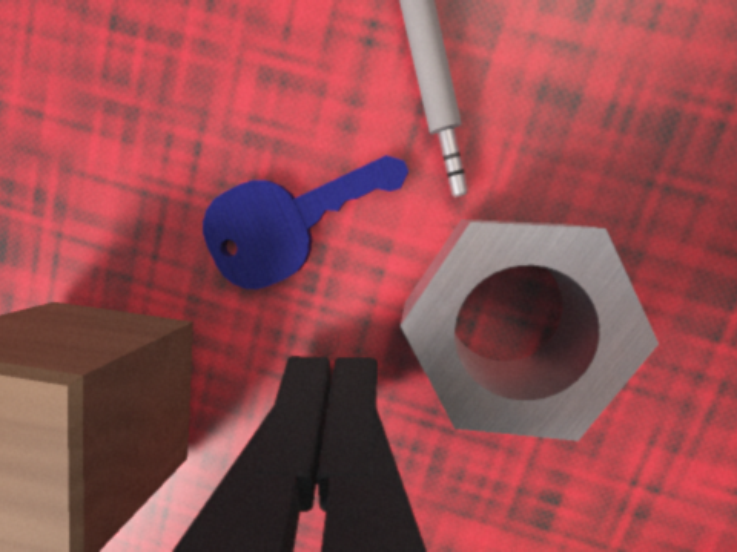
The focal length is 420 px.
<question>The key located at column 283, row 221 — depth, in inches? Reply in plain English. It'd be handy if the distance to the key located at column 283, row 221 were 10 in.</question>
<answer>It's about 3.7 in away.</answer>
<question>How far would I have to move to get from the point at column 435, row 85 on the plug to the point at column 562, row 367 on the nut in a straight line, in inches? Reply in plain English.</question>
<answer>Estimated: 2.4 in.</answer>
